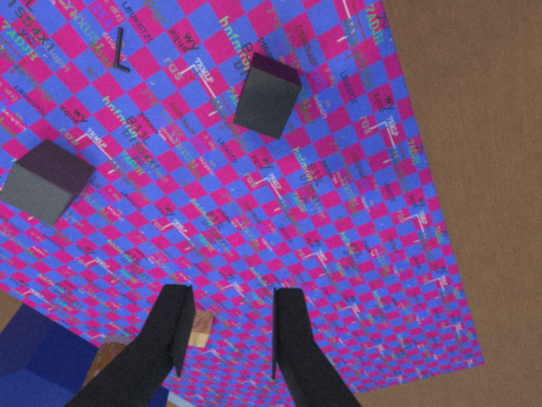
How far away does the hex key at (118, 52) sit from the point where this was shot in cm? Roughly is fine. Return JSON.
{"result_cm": 30}
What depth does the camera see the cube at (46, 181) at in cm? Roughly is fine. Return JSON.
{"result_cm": 33}
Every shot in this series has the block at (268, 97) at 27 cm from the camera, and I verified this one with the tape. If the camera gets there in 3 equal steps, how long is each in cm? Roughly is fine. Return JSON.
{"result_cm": 9}
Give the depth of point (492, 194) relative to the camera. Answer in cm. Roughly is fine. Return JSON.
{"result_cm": 150}
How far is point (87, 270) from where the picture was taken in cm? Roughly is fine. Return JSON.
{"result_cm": 49}
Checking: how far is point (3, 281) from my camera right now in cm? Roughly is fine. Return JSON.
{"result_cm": 50}
